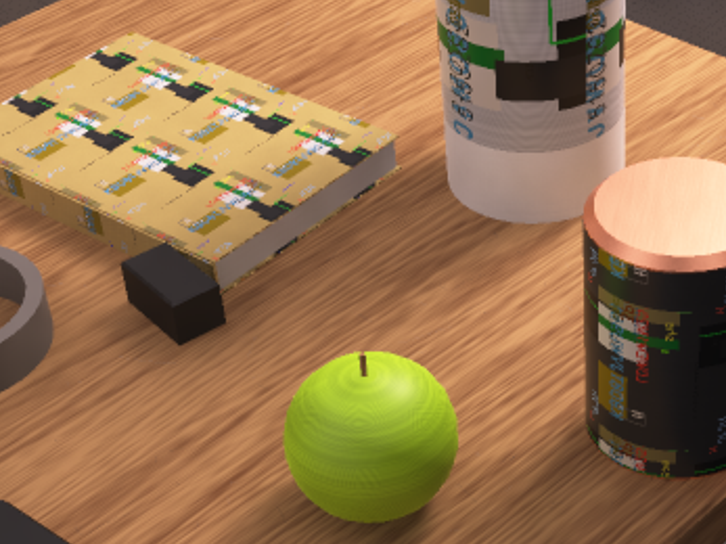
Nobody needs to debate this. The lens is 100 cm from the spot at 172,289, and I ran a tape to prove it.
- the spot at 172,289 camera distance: 100 cm
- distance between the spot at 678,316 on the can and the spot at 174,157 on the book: 41.6 cm
